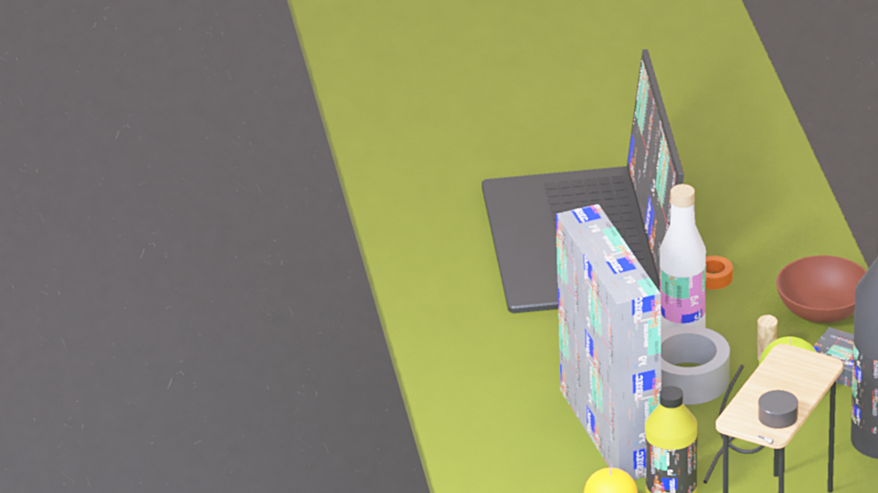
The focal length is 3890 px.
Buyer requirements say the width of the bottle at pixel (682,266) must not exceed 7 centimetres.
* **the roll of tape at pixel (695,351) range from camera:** 513 centimetres
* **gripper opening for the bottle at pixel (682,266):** 6 centimetres
